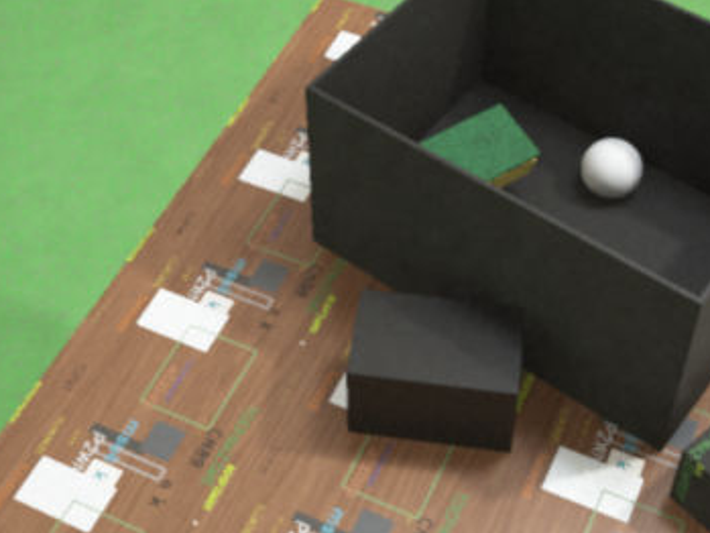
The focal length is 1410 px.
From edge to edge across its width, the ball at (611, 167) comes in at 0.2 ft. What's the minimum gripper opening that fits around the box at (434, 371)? 0.5 ft.
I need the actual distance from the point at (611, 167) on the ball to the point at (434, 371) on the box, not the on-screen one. 1.1 ft.
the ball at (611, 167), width 0.2 ft.
